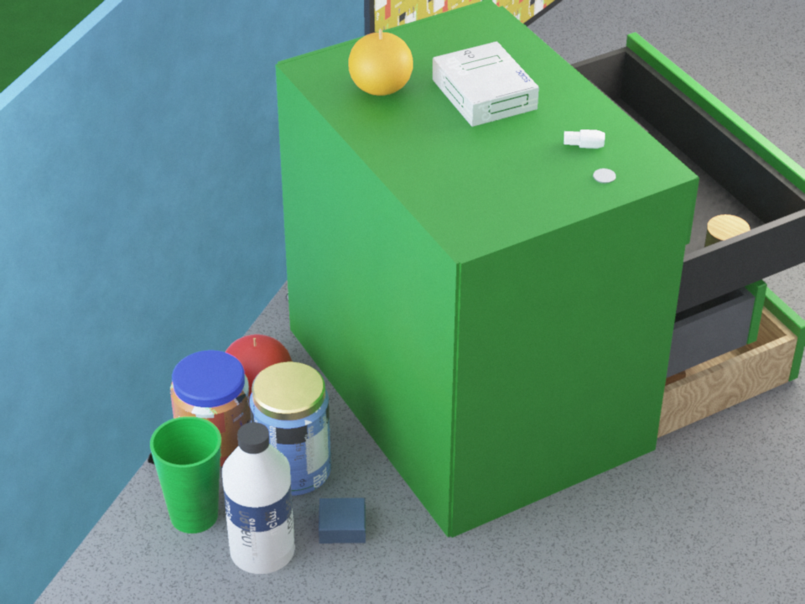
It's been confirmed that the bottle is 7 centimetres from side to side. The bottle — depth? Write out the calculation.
True size = 7.0 cm (your figure)
Opposite edges: (225, 500), (291, 495)
Size in pixels = sqrt((291 - 225)**2 + (500 - 495)**2) = 66 px
Focal length ~ 1690 px
Depth = focal length * true size / size in pixels = 1690 * 7.0 / 66 = 179.2 cm
